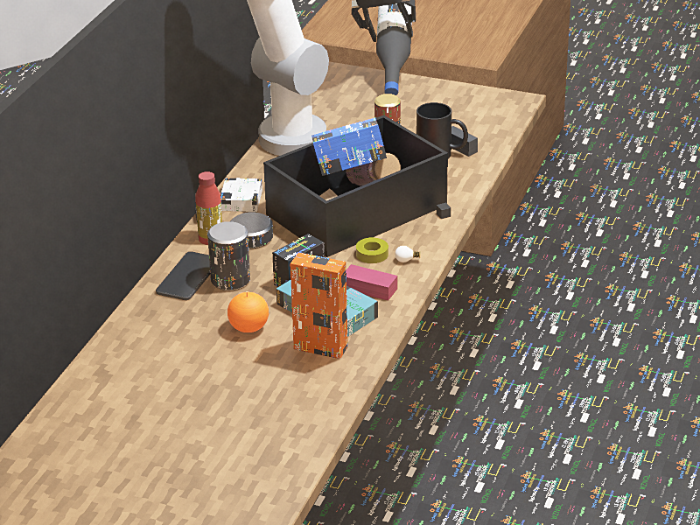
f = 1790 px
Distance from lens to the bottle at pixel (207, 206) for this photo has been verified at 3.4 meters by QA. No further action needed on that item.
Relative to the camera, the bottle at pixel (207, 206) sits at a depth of 3.4 meters.
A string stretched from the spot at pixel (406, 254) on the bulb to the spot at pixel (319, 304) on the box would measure 0.3 meters.
